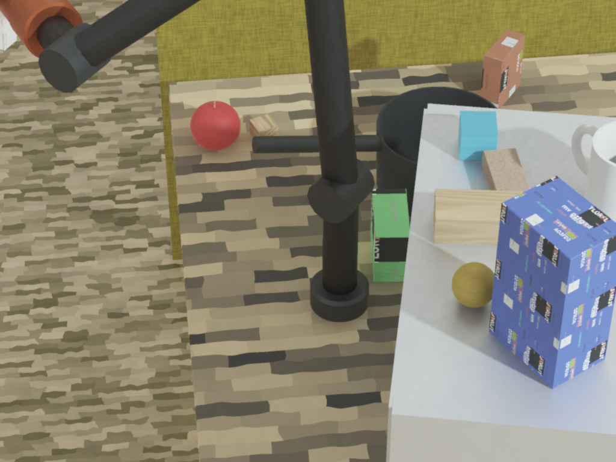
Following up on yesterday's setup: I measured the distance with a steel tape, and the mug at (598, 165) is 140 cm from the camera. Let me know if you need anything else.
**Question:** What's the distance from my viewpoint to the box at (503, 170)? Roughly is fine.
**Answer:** It's 147 cm away.

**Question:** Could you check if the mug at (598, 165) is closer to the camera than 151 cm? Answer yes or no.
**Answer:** Yes

